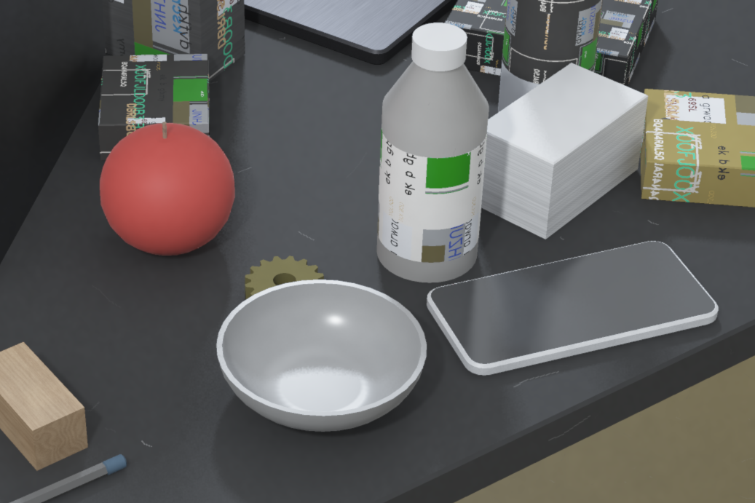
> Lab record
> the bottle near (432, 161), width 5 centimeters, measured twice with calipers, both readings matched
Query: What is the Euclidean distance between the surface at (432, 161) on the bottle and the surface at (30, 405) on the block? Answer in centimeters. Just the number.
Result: 22
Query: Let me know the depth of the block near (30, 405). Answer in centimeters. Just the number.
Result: 85
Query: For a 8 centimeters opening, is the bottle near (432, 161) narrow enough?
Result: yep
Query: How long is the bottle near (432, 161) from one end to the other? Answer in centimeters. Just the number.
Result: 13
